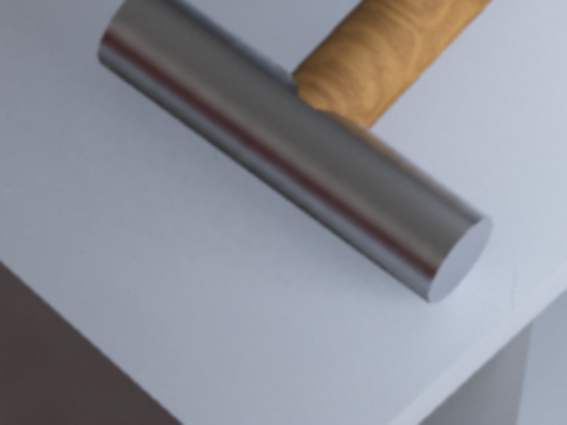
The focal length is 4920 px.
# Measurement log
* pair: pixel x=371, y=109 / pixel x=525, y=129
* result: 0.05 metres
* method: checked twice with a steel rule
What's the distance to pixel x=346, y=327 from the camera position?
1.39 metres
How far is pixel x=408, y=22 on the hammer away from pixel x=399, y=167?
0.05 metres
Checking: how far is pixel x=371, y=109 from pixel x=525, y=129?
0.05 metres
